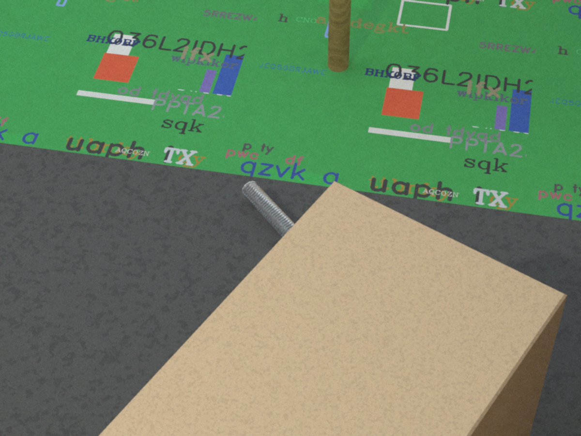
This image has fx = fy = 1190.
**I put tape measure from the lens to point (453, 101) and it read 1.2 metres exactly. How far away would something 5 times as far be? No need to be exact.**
6 metres

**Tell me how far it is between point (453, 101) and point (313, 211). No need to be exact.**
roughly 0.91 metres

